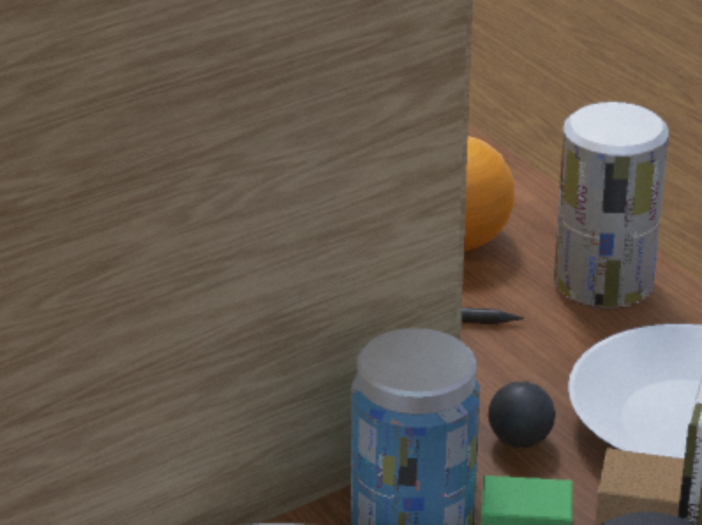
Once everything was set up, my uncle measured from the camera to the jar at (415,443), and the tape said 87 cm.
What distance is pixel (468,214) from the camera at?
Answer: About 108.7 cm
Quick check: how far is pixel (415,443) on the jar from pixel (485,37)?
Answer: About 191.2 cm
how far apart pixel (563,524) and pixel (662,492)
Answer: About 4.4 cm
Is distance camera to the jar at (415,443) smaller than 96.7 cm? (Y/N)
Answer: Y
